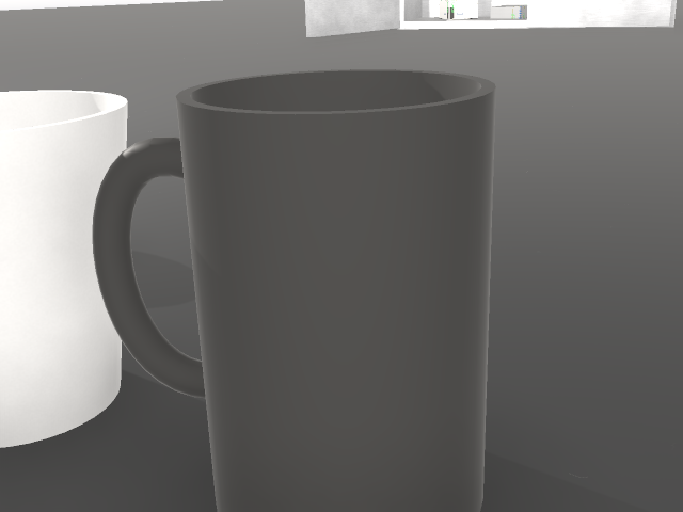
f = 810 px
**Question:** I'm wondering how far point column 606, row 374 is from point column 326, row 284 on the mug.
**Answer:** 14.5 cm

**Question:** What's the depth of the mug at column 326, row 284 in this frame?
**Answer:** 15.6 cm

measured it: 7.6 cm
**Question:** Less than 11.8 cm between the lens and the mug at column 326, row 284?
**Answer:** Yep

